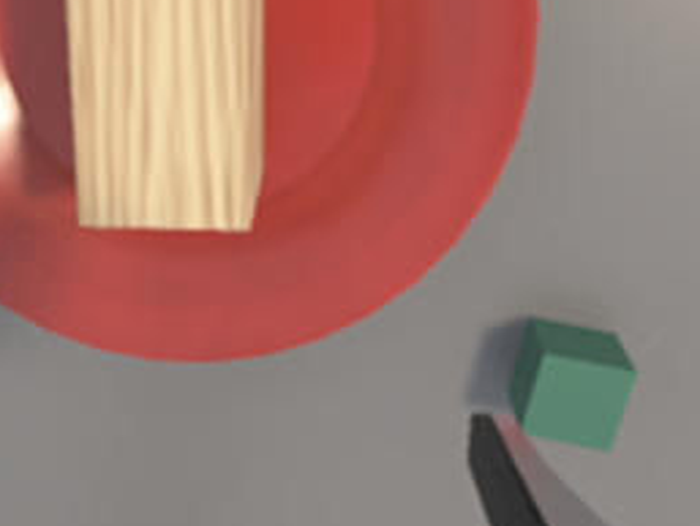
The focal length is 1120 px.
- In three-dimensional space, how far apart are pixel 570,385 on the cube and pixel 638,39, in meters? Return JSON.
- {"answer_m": 0.09}
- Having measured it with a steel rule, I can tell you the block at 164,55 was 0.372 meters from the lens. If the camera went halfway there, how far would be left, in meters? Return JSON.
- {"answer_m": 0.186}
